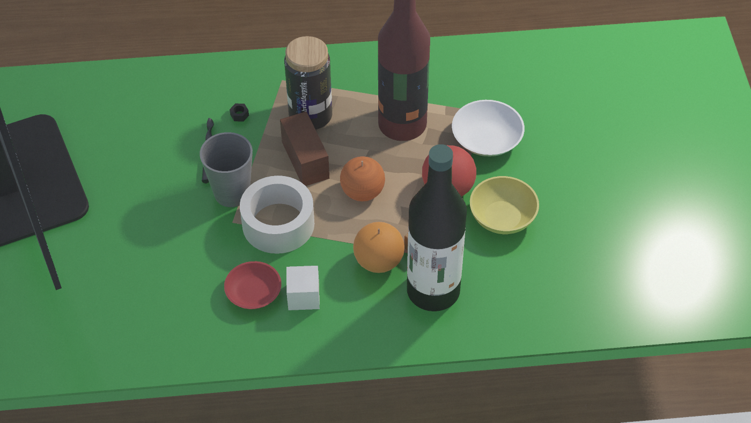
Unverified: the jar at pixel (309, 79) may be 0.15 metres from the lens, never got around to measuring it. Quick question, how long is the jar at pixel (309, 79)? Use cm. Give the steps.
Distance ≈ 201.3 cm
Edge pixels: (306, 36), (309, 117)
Size in pixels = √((309 - 306)² + (117 - 36)²) = 81 px
Focal length ≈ 1340 px
True size = distance · size in pixels / focal length = 201.3 · 81 / 1340 = 12.2 cm
